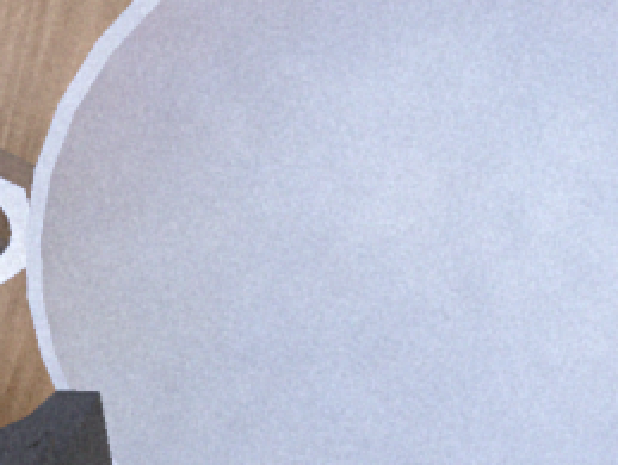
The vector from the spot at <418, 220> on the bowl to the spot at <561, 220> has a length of 39 mm.
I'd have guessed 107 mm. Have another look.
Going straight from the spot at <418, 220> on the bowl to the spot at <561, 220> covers 39 mm.
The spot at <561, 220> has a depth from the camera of 188 mm.
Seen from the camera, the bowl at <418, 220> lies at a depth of 194 mm.
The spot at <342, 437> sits 199 mm from the camera.
